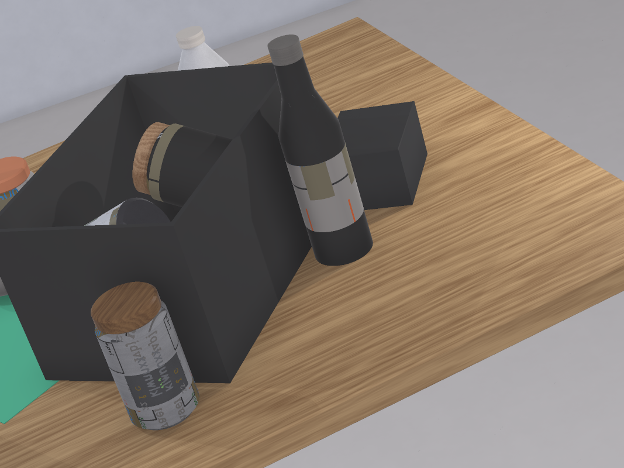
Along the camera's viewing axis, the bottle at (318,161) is 1.37m out.
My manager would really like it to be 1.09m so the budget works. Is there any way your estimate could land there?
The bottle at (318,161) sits 1.37m from the camera.
